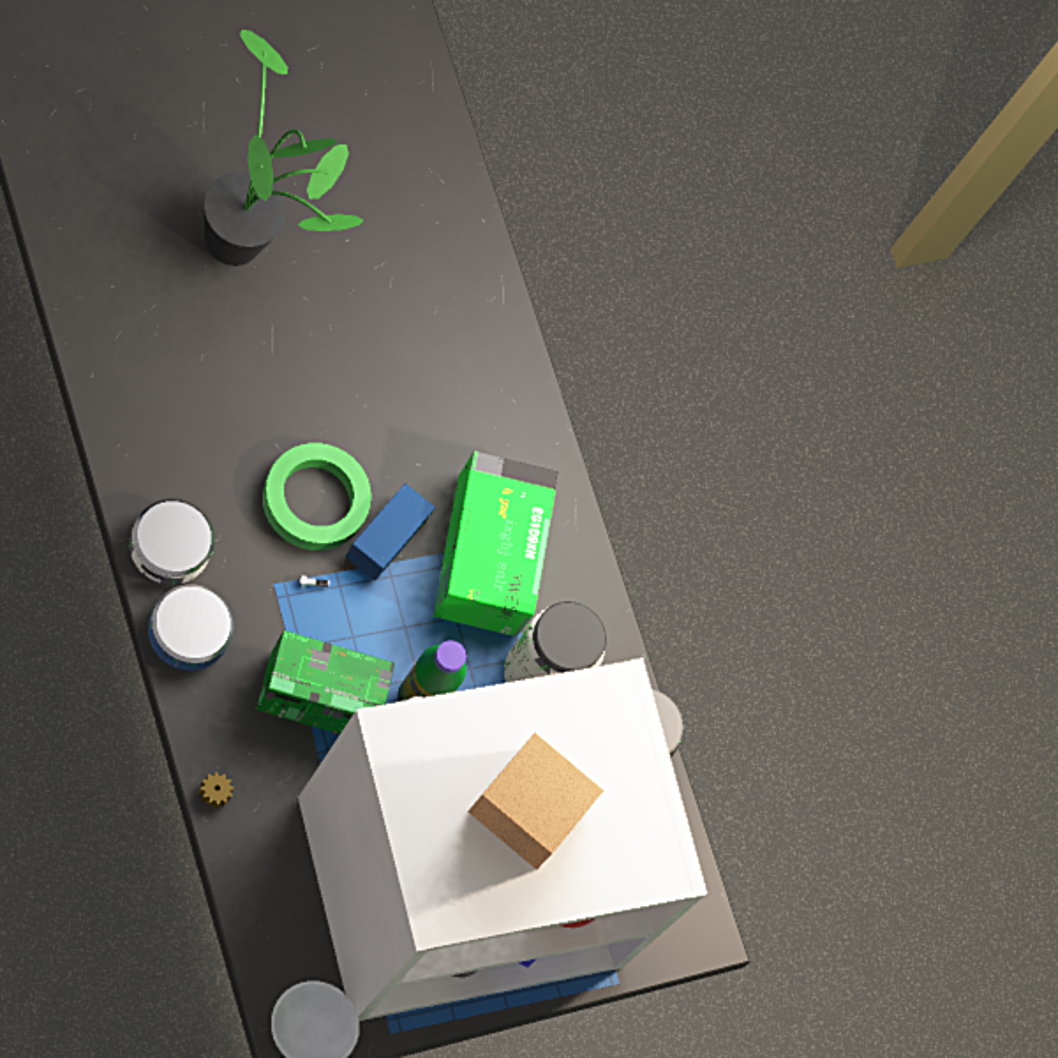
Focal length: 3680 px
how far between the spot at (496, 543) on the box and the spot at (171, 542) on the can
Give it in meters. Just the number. 0.34
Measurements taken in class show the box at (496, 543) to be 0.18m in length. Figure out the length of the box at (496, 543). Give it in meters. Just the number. 0.18
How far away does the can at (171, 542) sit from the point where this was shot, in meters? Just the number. 3.89
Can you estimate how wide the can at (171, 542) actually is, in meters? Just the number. 0.08
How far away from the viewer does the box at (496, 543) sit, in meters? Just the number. 3.92
